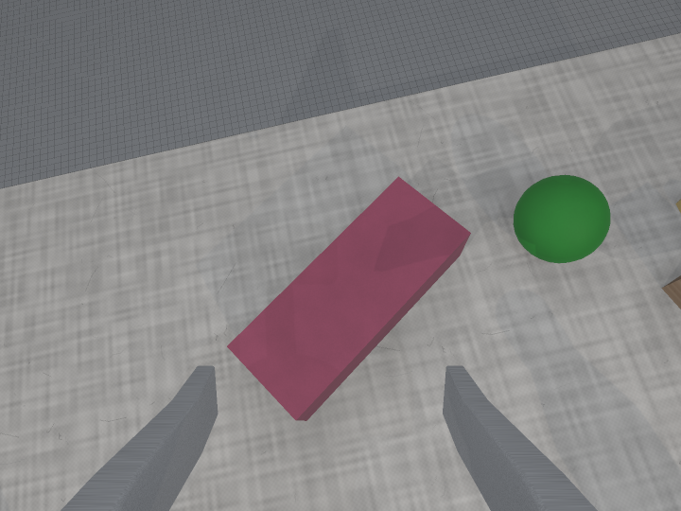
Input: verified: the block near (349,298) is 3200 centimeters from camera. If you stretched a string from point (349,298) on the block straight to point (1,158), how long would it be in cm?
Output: 126.9 centimeters
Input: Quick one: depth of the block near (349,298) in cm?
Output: I think there's been a mix-up: it looks like 27.8 centimeters, not 3200 centimeters.
